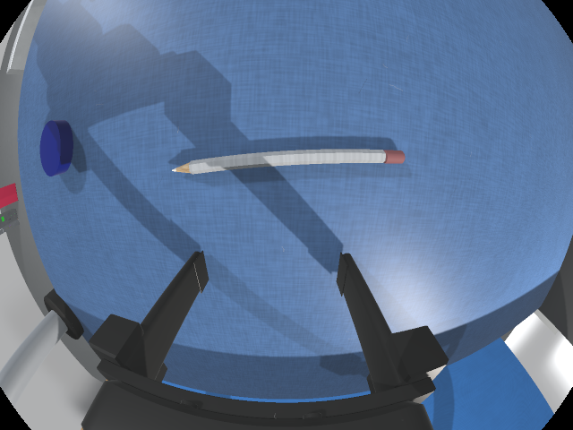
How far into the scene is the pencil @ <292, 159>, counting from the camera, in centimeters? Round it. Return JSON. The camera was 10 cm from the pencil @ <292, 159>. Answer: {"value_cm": 10}
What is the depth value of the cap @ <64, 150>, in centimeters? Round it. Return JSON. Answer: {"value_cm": 9}
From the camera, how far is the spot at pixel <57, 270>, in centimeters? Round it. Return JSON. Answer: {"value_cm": 14}
